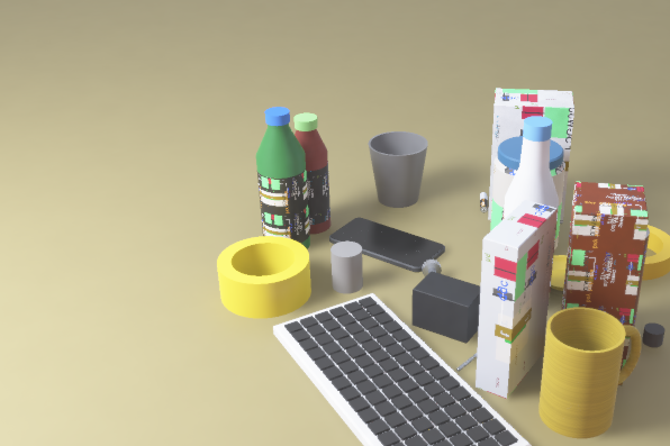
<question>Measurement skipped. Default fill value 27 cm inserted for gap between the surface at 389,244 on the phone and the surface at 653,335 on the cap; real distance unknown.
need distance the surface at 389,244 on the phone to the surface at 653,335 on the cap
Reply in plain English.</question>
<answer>Estimated: 36 cm.</answer>
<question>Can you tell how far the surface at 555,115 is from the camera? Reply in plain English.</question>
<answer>It's 114 cm away.</answer>
